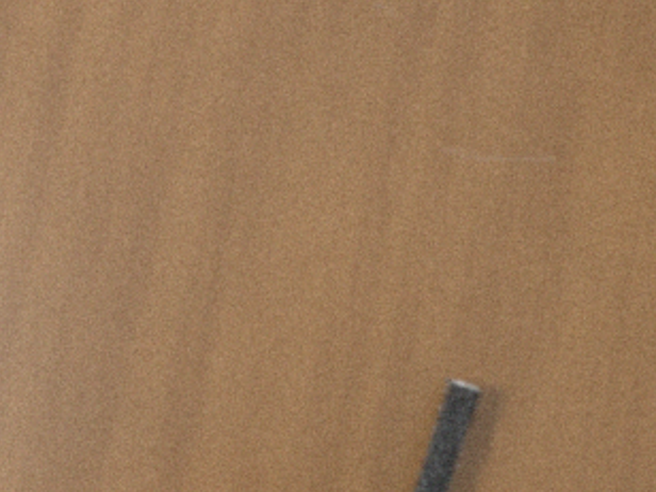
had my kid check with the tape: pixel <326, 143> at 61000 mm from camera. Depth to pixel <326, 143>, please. Roughly 208 mm. The 61000 mm figure must have the wrong number or unit.
